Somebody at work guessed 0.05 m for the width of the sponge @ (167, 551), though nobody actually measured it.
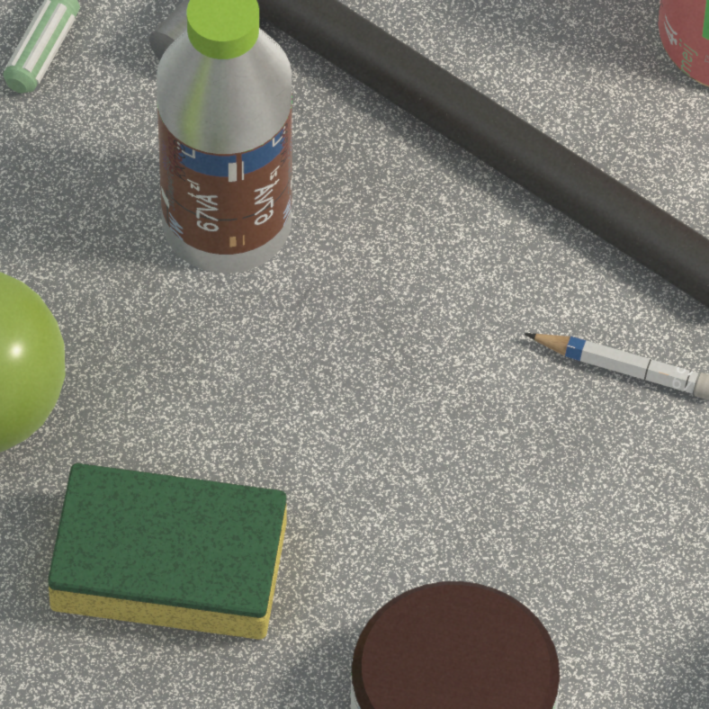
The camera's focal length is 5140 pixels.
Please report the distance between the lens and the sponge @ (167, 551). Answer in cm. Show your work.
Physical size ≈ 6.4 cm
Edges: (157, 624), (177, 476)
Apparent size = √((177 - 157)² + (624 - 476)²) = 149 px
Depth = focal length · physical size / apparent size = 5140 · 6.4 / 149 = 220.8 cm
